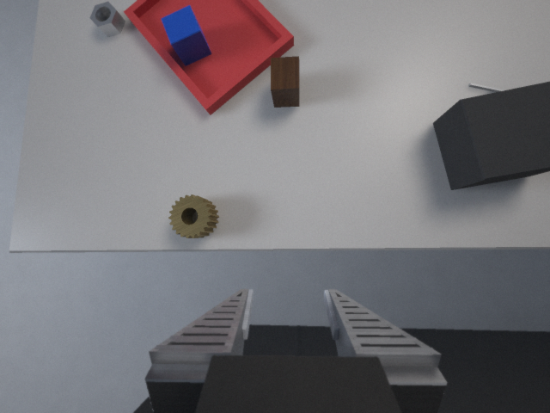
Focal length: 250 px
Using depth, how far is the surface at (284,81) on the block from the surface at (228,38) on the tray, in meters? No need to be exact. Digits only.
0.09
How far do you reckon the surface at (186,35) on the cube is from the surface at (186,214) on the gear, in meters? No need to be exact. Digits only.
0.16
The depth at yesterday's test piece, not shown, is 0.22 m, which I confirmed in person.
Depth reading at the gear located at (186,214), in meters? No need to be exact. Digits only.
0.22
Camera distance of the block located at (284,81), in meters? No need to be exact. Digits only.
0.21
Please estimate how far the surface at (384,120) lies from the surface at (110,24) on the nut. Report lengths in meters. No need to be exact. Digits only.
0.29
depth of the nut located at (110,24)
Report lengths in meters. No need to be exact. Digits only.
0.25
